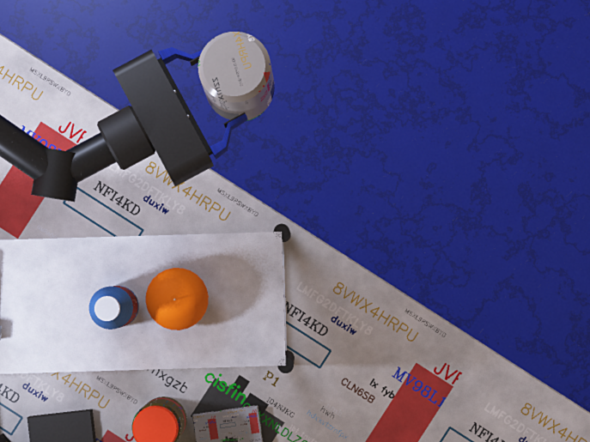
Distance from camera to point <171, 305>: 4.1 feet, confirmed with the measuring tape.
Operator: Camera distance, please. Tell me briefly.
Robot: Seen from the camera, point <171, 305> lies at a depth of 4.1 feet.
